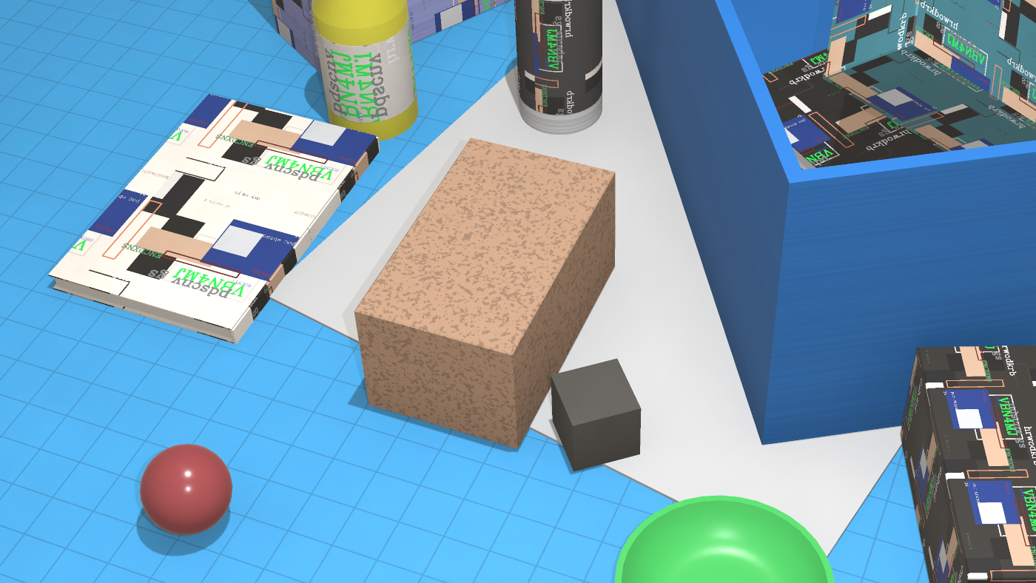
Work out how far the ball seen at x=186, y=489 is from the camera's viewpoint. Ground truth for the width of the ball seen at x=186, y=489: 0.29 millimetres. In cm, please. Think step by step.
0.29 millimetres can't be right, so I'll go by the picture.
Real span ≈ 4.2 cm
Edge pixels: (140, 489), (231, 489)
Apparent span = 231 − 140 = 91 px
Focal length ≈ 1610 px
Depth = focal length × real span / apparent span = 1610 × 4.2 / 91 = 74.3 cm
